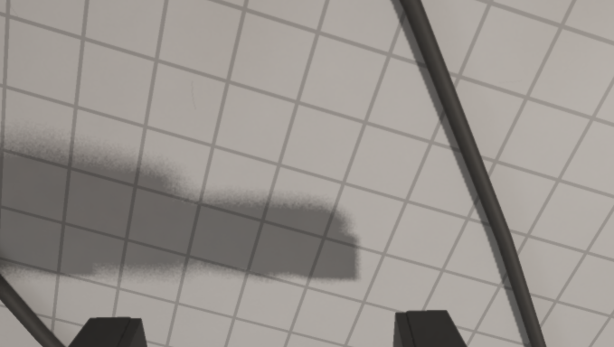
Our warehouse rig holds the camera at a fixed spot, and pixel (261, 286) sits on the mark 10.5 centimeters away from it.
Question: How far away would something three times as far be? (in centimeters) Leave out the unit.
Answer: 31.5

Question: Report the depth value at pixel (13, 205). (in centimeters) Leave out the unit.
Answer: 10

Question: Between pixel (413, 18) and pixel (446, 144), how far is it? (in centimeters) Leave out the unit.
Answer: 2.4

